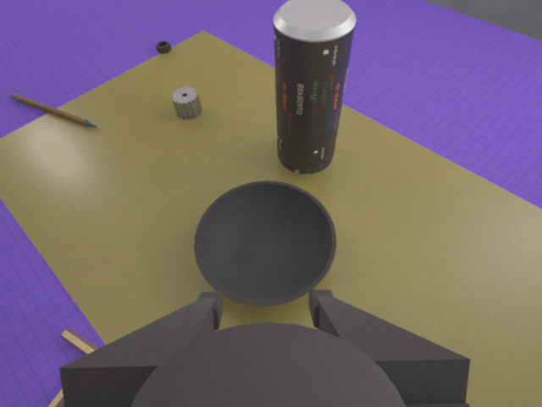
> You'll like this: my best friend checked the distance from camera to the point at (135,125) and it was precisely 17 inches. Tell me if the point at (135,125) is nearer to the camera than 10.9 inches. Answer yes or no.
No.
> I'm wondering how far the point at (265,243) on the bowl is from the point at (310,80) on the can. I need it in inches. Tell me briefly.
It comes to 5.9 inches.
